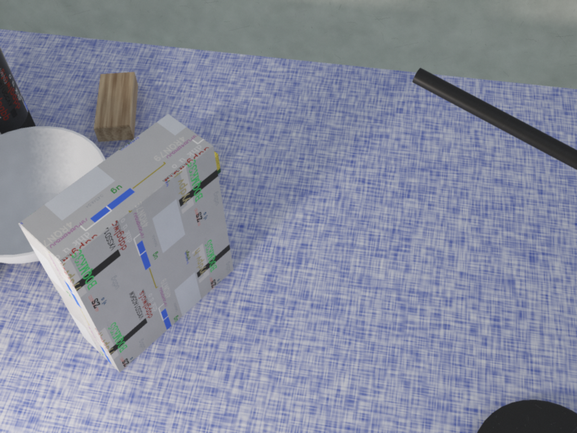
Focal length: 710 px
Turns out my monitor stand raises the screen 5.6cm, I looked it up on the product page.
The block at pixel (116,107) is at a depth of 92cm.
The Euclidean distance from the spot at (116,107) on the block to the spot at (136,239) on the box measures 35cm.
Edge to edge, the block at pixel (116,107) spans 5cm.
